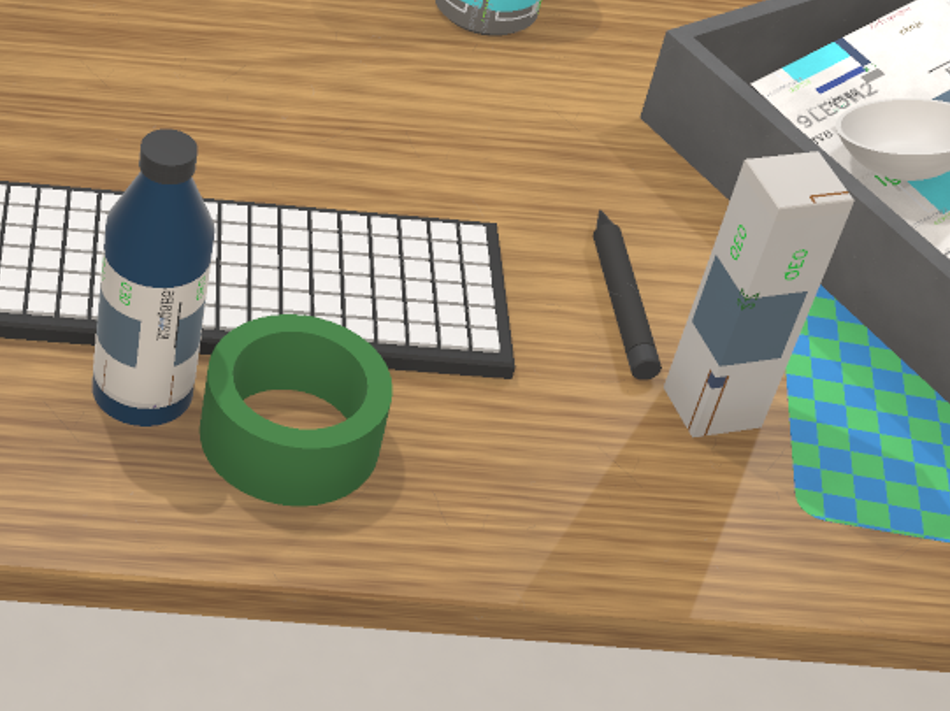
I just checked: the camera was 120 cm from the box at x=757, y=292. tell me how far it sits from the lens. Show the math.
Depth = 120.0 cm (given)
So the depth is 120.0 cm.
